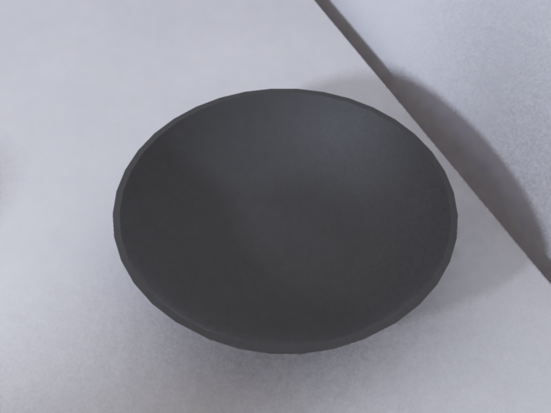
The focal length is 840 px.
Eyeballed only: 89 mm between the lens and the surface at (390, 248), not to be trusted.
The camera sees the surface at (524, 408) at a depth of 345 mm.
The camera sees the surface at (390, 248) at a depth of 388 mm.
